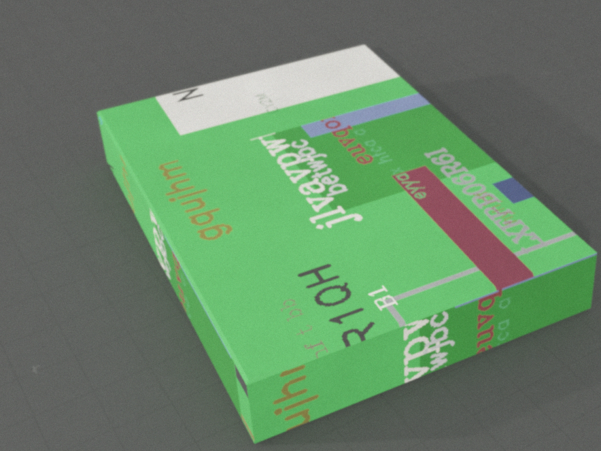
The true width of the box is 0.1 meters.
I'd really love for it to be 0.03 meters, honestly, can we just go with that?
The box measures 0.1 meters across.
